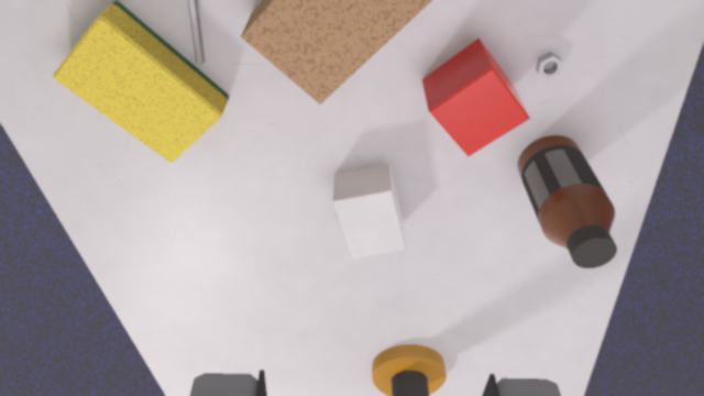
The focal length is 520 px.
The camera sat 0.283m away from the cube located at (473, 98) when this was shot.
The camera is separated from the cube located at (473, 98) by 0.283m.
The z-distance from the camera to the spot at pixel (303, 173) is 0.367m.
